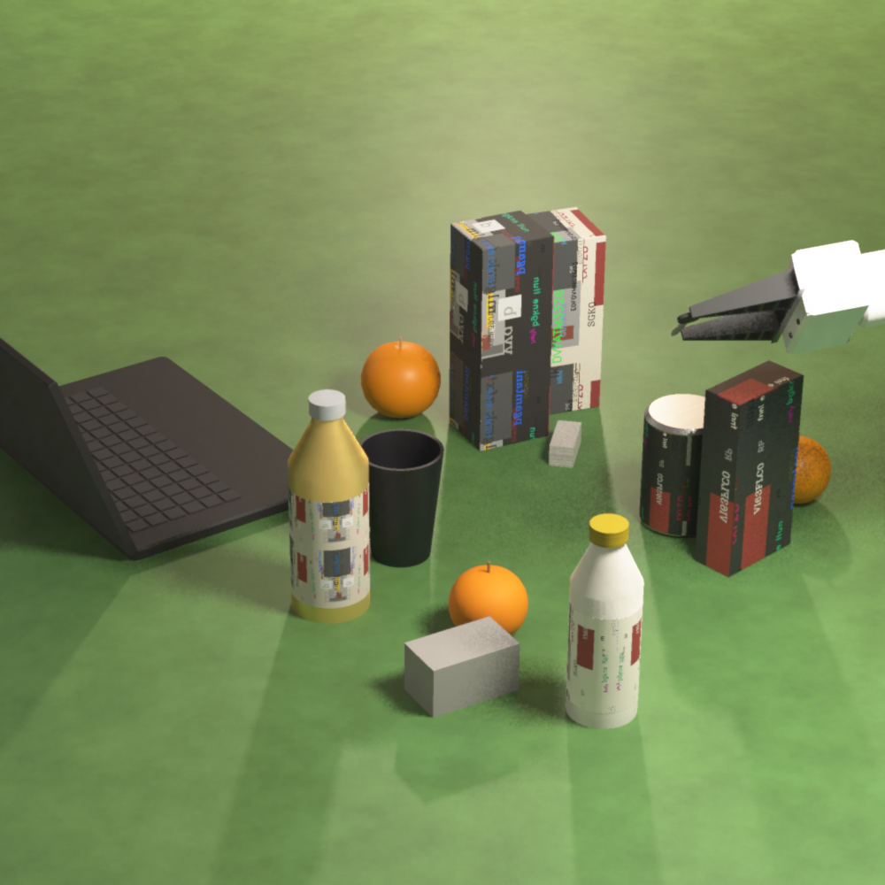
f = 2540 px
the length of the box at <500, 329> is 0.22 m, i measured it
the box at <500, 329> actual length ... 0.22 m.
